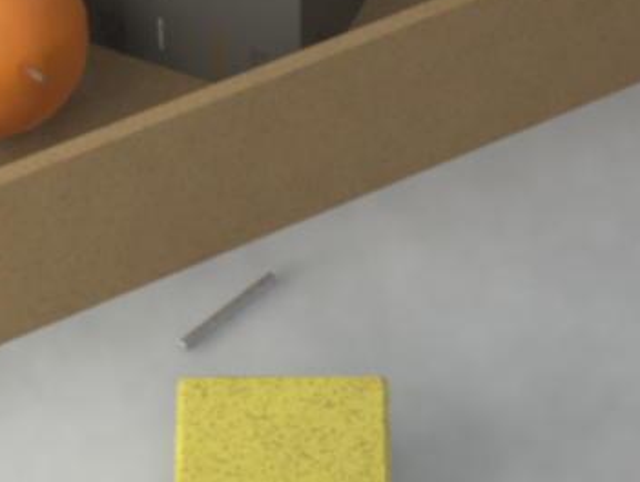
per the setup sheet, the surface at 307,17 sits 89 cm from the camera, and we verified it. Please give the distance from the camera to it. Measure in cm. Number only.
89

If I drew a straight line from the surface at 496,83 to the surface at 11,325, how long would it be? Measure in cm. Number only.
16.1

